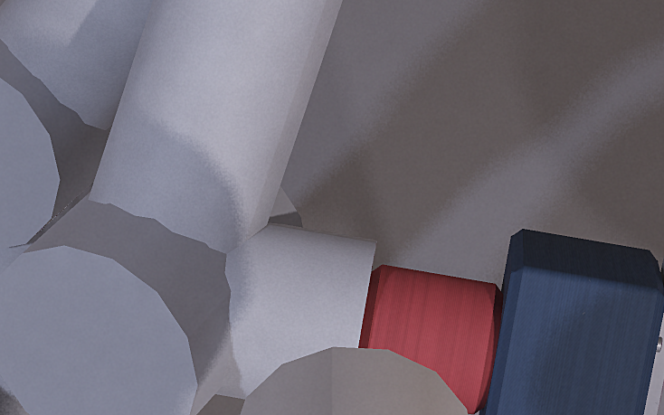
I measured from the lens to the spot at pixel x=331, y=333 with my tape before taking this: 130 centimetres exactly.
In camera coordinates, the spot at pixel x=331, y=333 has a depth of 130 centimetres.
